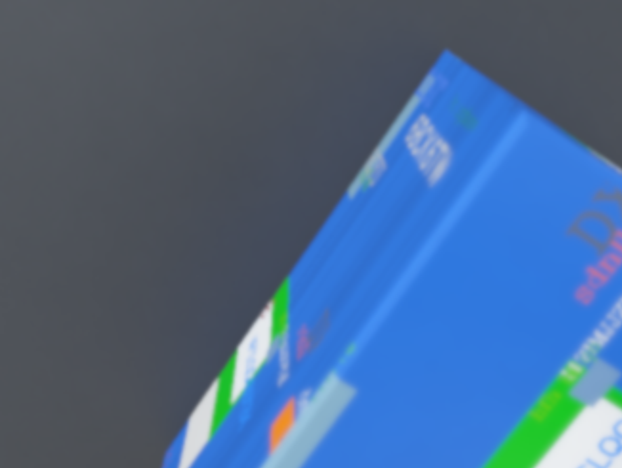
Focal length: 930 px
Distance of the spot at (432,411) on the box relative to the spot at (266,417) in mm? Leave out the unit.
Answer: 20
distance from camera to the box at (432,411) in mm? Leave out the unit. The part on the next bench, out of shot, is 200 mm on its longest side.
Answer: 89
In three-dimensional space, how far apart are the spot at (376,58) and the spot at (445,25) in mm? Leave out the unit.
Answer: 10
